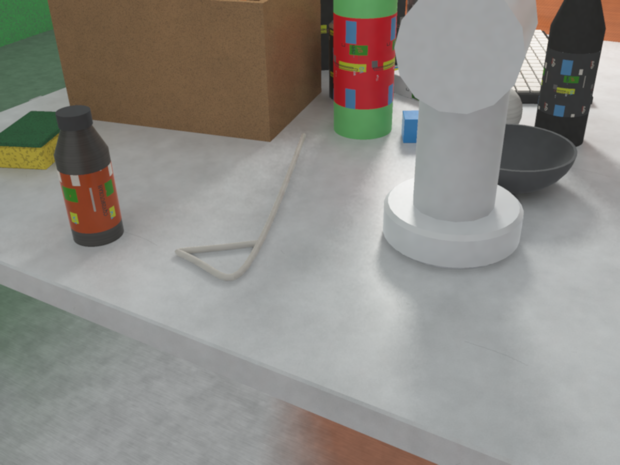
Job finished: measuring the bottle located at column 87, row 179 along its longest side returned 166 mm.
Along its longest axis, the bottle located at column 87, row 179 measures 166 mm.
